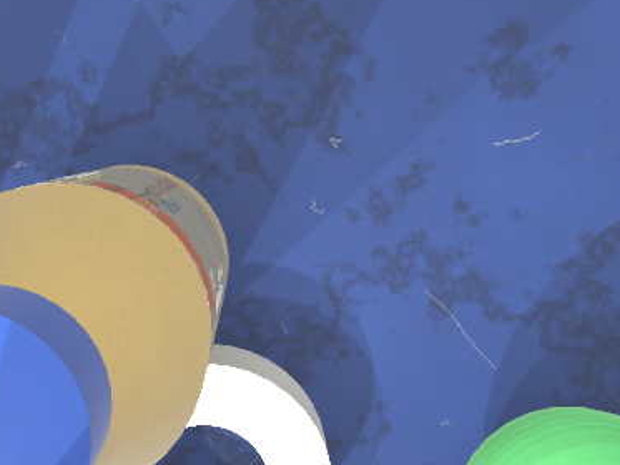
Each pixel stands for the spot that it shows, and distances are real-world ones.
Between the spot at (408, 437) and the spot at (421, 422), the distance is 5 mm.
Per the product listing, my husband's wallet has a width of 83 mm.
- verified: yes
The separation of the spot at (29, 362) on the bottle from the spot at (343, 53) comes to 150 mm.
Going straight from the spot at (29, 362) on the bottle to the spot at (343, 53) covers 150 mm.
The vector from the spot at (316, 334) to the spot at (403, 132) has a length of 61 mm.
